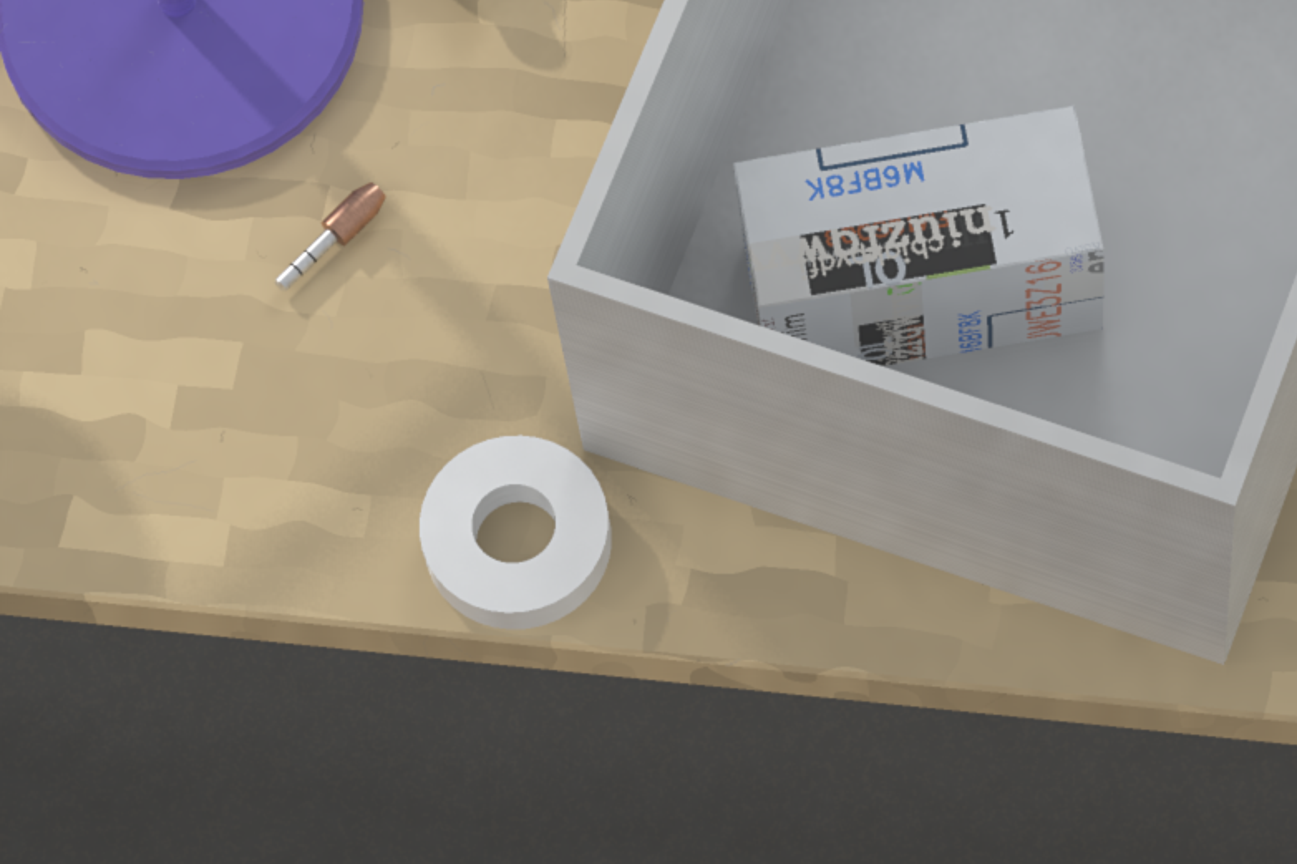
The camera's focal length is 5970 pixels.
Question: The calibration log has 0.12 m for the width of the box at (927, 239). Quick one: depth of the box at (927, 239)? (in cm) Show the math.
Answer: Actual span = 12.0 cm (as stated)
Opposite edges: (750, 274), (1095, 215)
Span in pixels = √((1095 − 750)² + (274 − 215)²) = 350 px
Distance = focal length × actual span ÷ span in pixels = 5970 × 12.0 ÷ 350 = 204.7 cm
